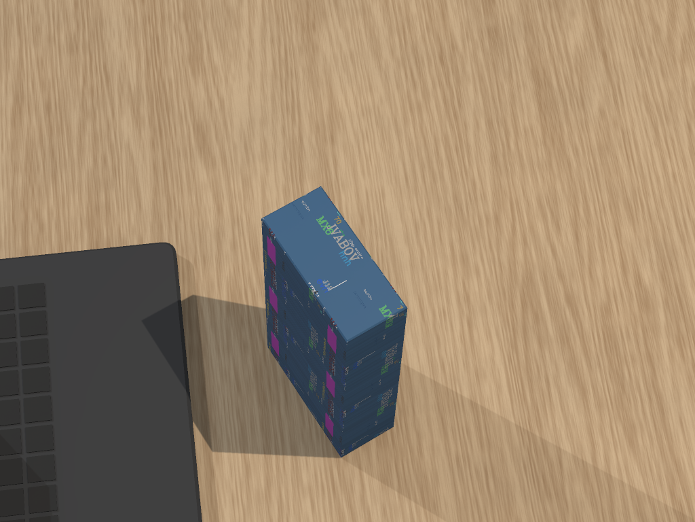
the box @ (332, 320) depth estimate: 93.2 centimetres
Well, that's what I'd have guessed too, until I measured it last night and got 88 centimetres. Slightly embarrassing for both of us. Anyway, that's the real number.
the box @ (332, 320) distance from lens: 88 centimetres
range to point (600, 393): 104 centimetres
